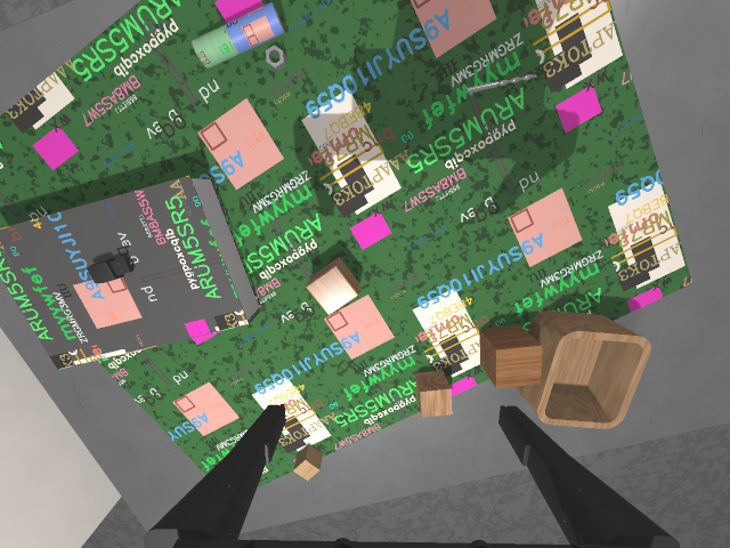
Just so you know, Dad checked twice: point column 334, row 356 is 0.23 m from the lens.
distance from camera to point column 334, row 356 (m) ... 0.23
